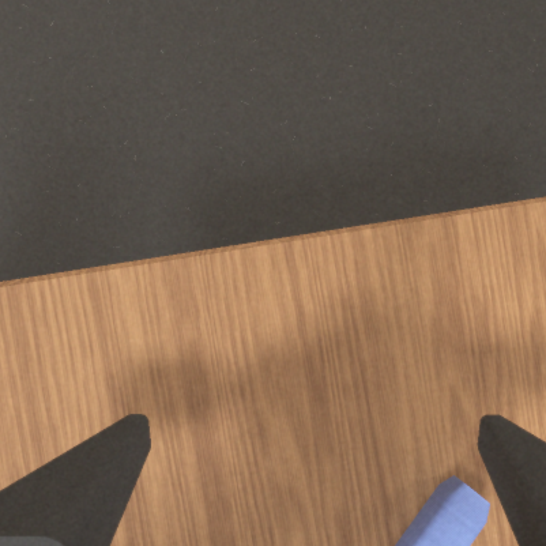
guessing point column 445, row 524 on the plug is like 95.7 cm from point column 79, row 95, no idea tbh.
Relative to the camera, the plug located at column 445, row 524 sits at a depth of 18.4 cm.
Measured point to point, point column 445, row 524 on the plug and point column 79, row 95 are 106.5 cm apart.
